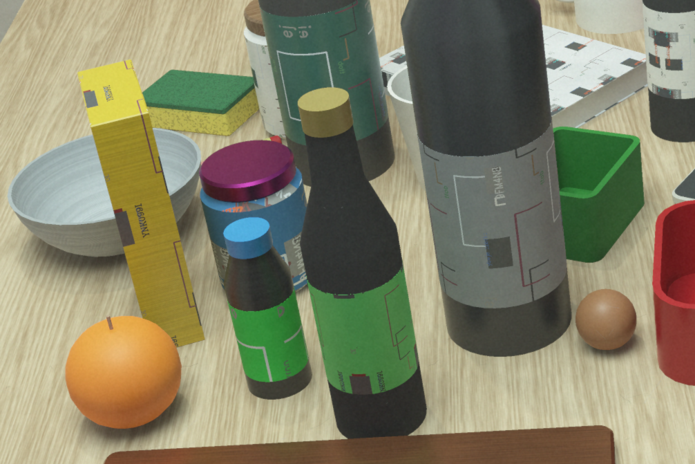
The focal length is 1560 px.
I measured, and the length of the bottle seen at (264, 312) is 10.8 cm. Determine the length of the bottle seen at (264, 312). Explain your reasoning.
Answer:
Actual size ≈ 10.8 cm (your figure)
No estimate is needed, so the answer is 10.8 cm.
